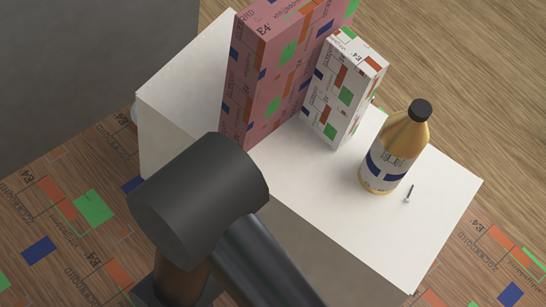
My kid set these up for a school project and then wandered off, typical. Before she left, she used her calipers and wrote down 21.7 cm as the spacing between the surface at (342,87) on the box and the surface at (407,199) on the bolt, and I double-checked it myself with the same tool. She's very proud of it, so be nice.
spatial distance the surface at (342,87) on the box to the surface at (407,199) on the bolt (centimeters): 21.7
